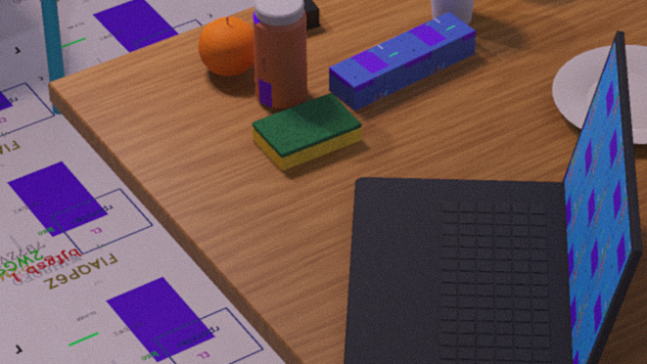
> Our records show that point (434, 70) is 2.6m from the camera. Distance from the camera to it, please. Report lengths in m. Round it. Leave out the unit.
2.6
